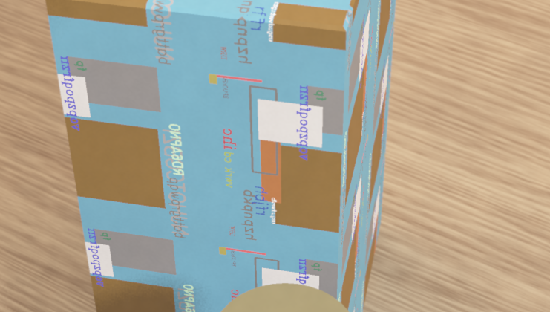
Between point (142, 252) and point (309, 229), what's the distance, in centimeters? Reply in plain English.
Around 4.7 cm, point to point.
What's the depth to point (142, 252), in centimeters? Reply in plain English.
That's 31.5 cm.
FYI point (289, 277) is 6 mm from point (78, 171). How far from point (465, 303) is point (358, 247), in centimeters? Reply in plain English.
The distance is about 7.3 cm.
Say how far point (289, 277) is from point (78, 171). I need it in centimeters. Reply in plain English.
6 mm can't be right. It looks like about 6 cm.
